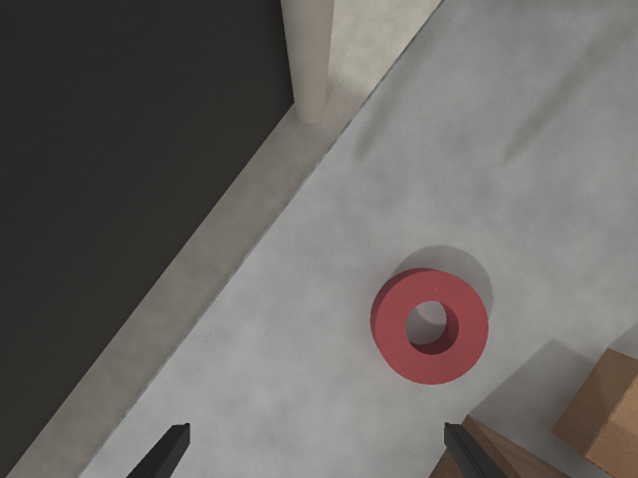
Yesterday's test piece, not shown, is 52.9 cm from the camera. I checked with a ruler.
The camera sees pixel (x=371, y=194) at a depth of 21.9 cm.
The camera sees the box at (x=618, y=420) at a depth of 19.6 cm.
